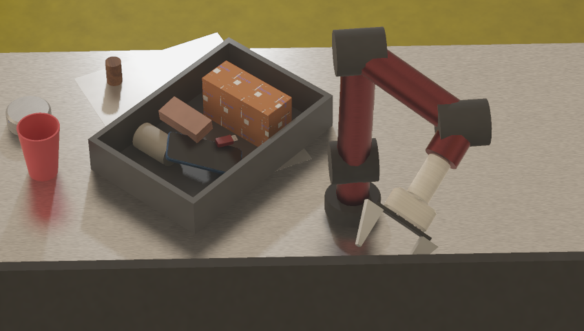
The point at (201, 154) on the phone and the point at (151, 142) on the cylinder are 0.1 m apart.
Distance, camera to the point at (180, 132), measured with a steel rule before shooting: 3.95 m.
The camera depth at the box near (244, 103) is 3.87 m.
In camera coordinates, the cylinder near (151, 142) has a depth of 3.86 m.
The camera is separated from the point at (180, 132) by 3.95 m.
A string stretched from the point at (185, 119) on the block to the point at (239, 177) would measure 0.16 m.
